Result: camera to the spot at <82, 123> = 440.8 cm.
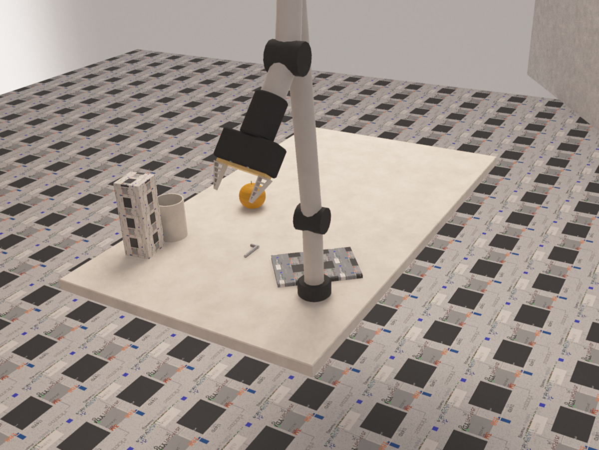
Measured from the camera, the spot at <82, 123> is 440.8 cm away.
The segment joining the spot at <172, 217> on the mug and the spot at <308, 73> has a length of 50.4 cm.
